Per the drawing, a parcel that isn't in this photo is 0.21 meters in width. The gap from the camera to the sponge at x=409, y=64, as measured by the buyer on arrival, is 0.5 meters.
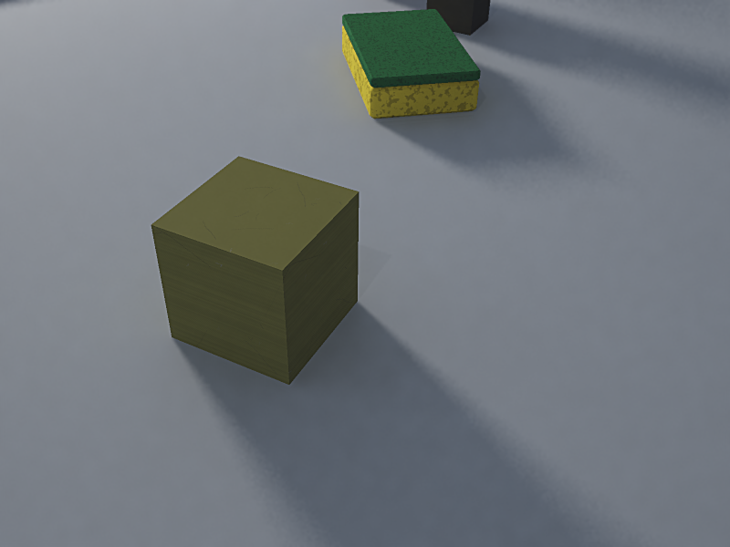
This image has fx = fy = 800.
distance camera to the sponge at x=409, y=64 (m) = 0.5
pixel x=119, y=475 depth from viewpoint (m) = 0.29
